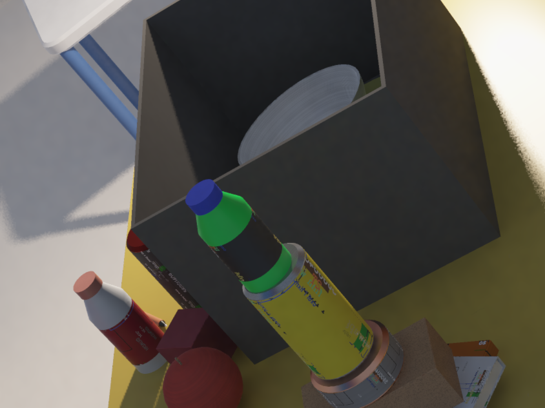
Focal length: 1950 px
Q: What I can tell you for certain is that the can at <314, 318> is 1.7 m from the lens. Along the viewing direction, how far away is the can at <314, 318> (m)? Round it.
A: 1.7 m from the camera.
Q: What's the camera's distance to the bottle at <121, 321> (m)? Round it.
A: 2.1 m.
